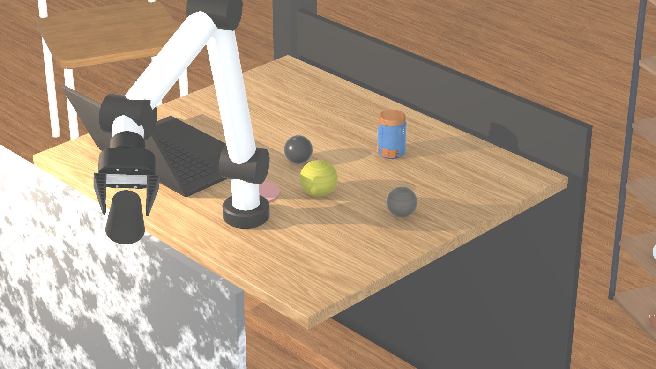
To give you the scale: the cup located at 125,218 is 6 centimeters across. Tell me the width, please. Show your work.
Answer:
Real span ≈ 6.0 cm, as given
Answer: 6.0 cm
